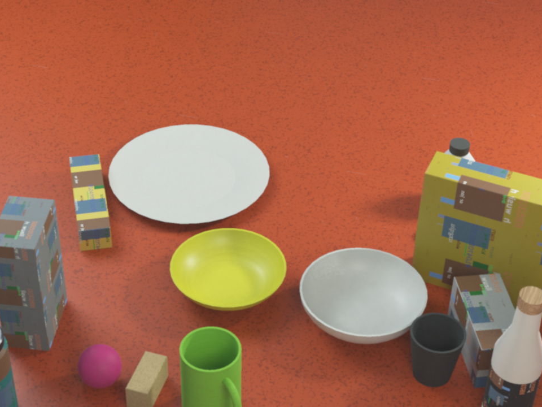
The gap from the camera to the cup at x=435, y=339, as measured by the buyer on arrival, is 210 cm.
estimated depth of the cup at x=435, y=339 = 210 cm
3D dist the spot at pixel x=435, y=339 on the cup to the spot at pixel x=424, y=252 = 21 cm
